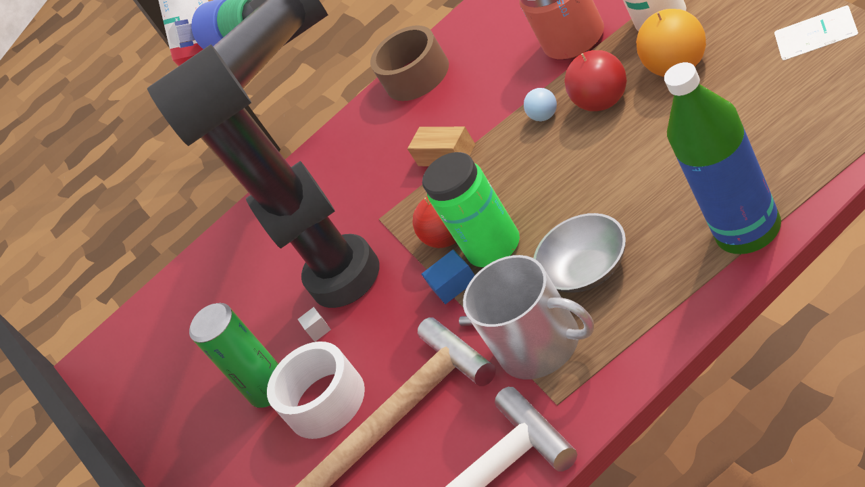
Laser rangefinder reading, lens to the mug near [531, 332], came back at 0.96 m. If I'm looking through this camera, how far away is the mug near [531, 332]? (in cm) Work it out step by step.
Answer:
Depth ≈ 96.0 cm (your figure)
No estimate is needed, so the answer is 96.0 cm.
